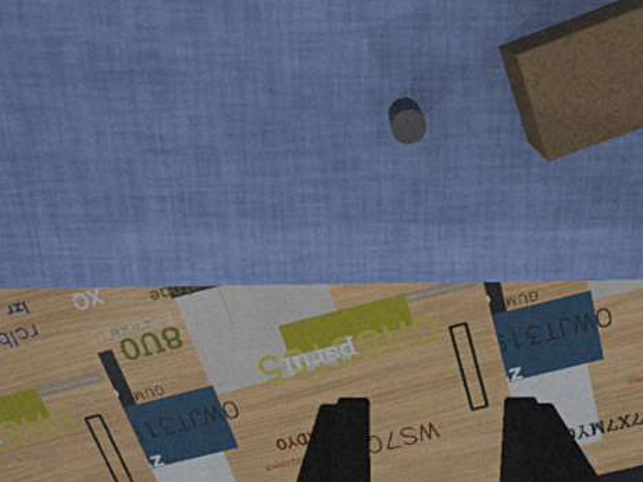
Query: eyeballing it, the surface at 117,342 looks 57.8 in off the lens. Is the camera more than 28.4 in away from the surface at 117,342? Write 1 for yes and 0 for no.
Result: 0
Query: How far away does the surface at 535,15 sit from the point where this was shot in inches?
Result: 15.3 in
